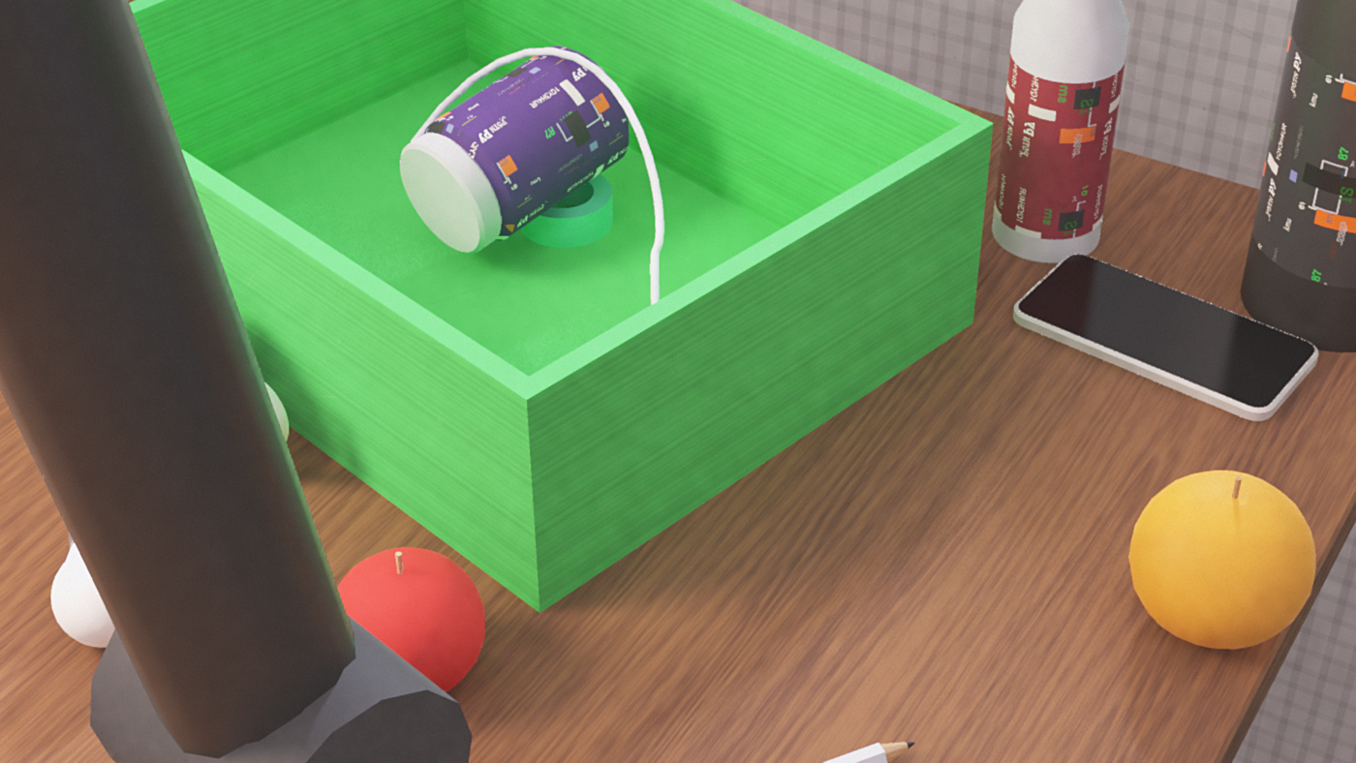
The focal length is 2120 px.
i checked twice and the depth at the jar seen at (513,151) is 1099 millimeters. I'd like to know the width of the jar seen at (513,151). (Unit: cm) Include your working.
Depth ≈ 109.9 cm, as given
Endpoints: (476, 94), (551, 207)
Span in the image = sqrt((551 - 476)^2 + (207 - 94)^2) = 136 px
True span = depth * span in the image / focal length = 109.9 * 136 / 2120 = 7.1 cm
